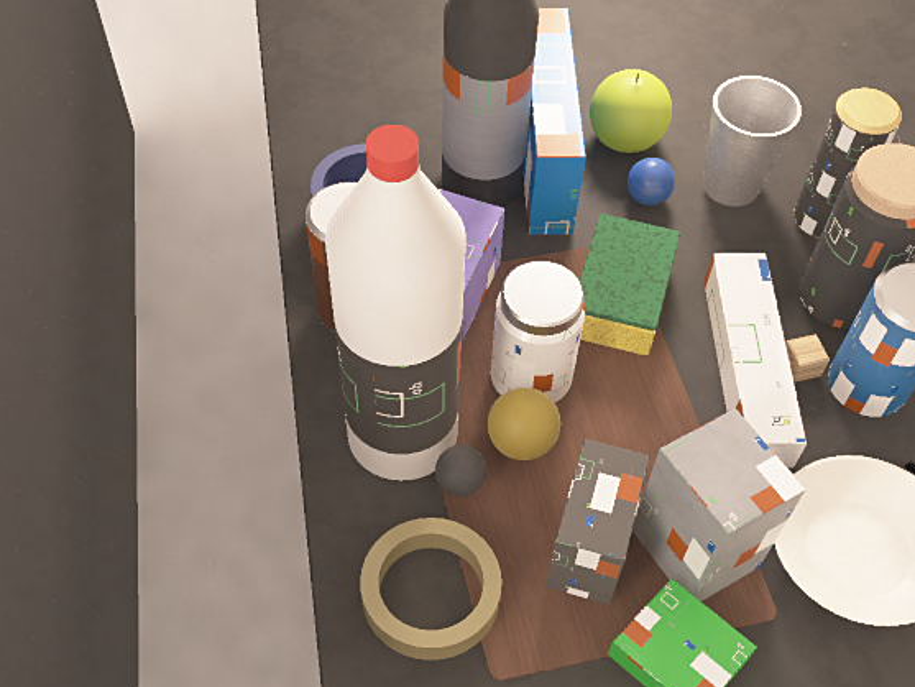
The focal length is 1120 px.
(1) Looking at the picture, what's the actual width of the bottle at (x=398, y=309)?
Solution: 8.3 centimetres
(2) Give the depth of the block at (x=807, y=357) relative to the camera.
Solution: 91.2 centimetres
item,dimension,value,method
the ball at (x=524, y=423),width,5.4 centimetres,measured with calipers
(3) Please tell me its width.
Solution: 5.4 centimetres
